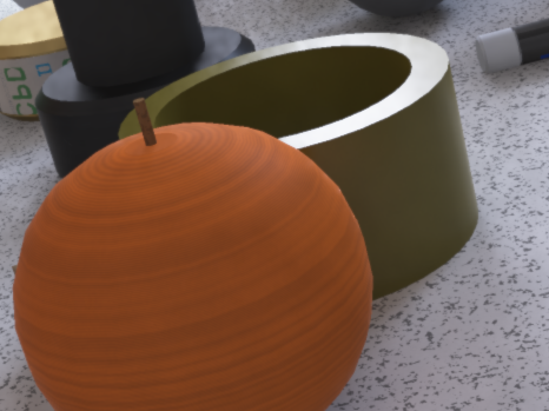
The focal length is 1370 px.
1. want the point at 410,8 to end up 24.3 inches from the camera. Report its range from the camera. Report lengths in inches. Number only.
23.2
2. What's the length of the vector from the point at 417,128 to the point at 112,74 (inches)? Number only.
6.2
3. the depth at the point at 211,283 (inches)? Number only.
10.7
